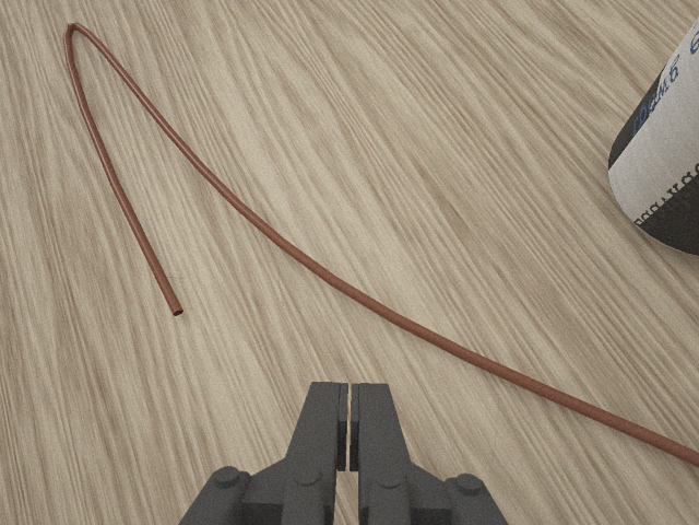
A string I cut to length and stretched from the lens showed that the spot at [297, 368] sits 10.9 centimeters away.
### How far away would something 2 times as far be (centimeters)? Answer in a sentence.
That comes to 21.8 centimeters.

